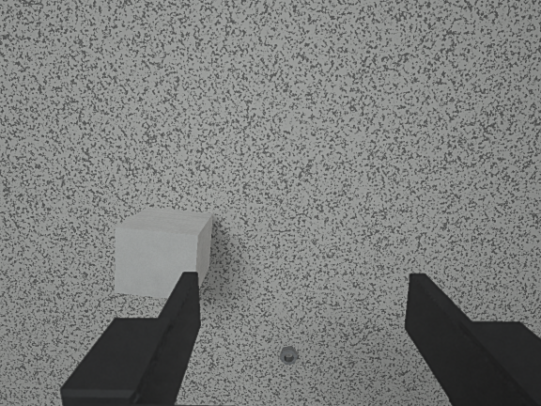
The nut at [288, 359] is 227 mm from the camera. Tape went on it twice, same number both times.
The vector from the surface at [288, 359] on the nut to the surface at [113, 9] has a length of 220 mm.
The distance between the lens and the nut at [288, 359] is 227 mm.
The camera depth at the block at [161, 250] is 168 mm.
